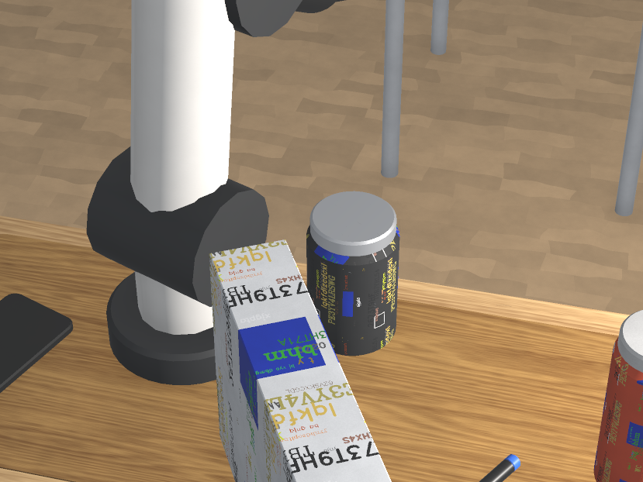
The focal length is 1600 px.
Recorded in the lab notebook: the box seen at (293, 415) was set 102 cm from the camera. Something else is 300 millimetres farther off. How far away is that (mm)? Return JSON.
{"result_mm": 1320}
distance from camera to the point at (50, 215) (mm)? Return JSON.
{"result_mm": 2516}
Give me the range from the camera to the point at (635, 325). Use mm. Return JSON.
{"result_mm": 1142}
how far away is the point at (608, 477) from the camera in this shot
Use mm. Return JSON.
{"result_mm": 1200}
